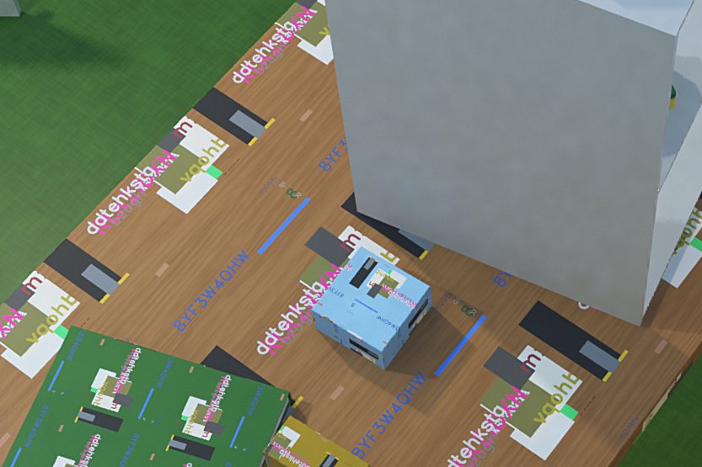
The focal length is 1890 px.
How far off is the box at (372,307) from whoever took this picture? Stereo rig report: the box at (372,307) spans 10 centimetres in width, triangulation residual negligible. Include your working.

Real span = 10.0 cm (your figure)
Opposite edges: (332, 283), (412, 331)
Apparent span = sqrt((412 - 332)^2 + (331 - 283)^2) = 93 px
Depth = focal length * real span / apparent span = 1890 * 10.0 / 93 = 203.2 cm
